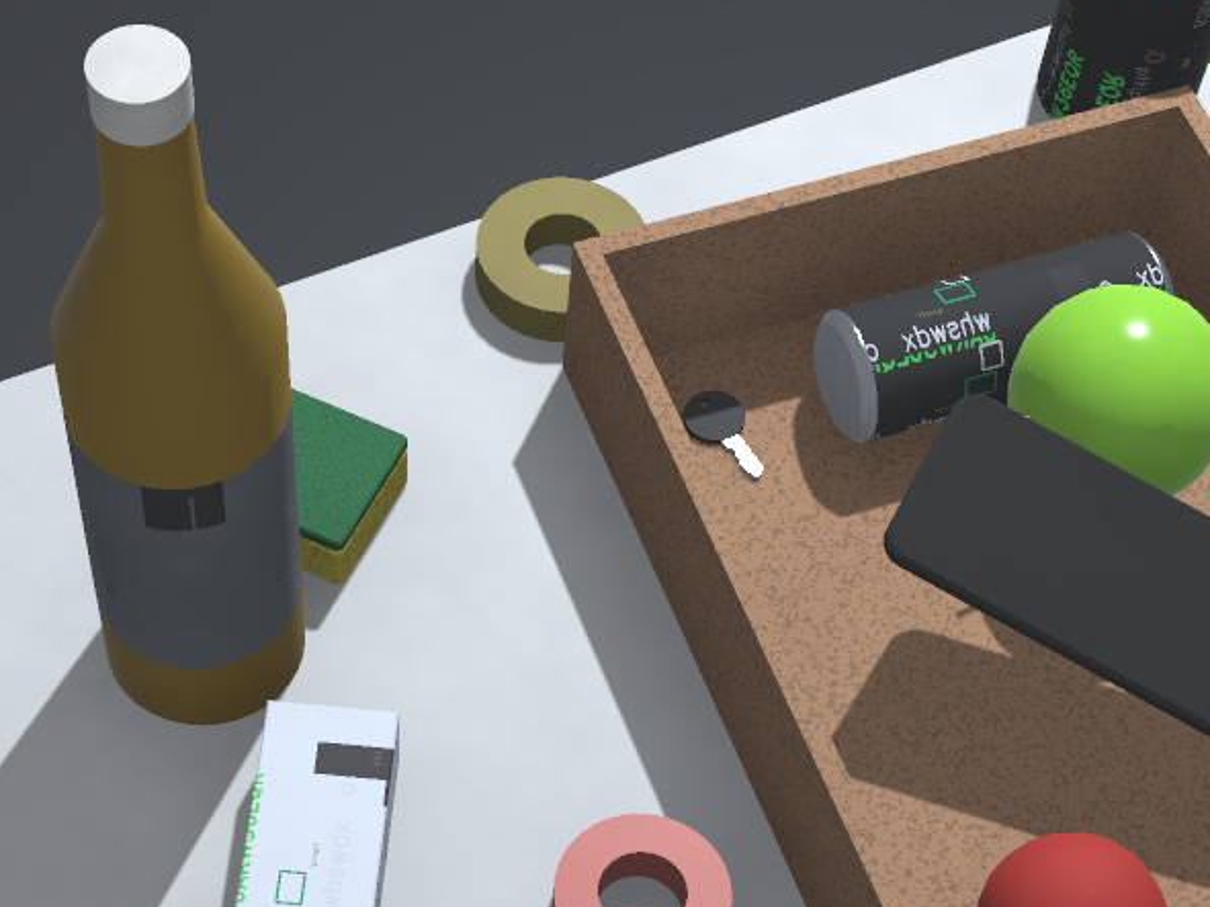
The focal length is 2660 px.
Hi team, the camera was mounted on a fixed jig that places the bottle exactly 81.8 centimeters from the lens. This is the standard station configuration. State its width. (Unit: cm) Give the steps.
Distance ≈ 81.8 cm (from the question)
Edges: (58, 381), (287, 367)
Span in pixels = √((287 − 58)² + (381 − 367)²) = 229 px
Physical span = distance × span in pixels / focal length = 81.8 × 229 / 2660 = 7.0 cm
